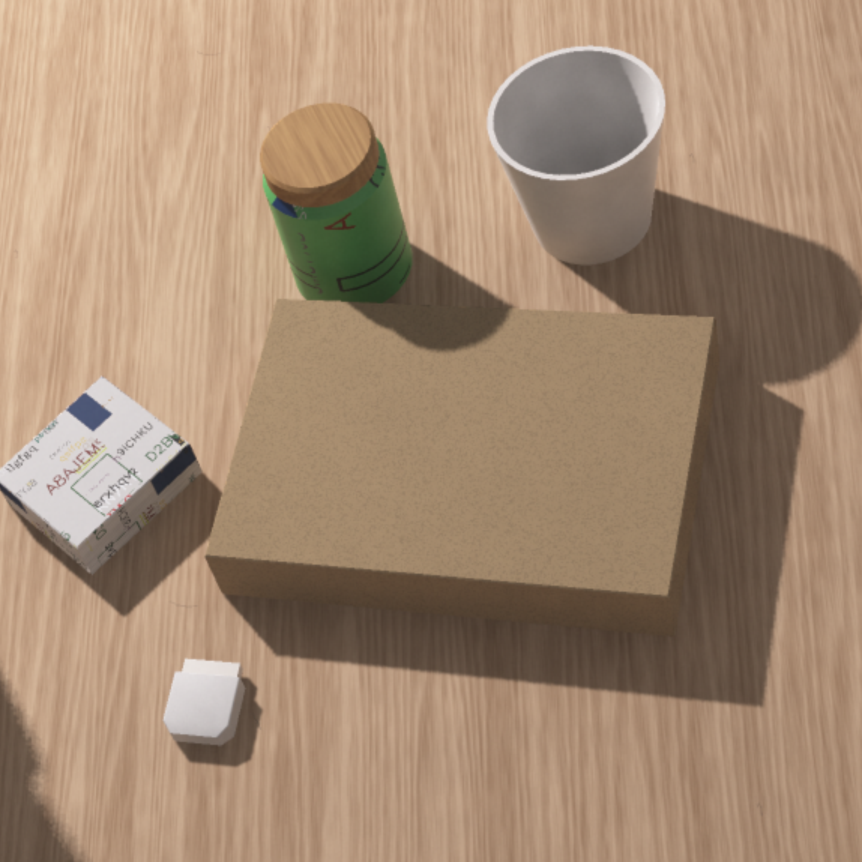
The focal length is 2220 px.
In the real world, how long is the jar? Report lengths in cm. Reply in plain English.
It comes to about 10.7 centimetres.

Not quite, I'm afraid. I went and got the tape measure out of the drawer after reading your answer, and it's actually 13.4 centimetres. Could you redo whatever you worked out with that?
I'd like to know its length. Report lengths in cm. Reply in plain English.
According to the information above, 13.4 centimetres.

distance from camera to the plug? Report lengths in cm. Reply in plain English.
It's 137 centimetres away.

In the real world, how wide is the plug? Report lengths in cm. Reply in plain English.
4.5 centimetres wide.

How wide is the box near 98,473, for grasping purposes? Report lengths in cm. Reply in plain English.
10.6 centimetres

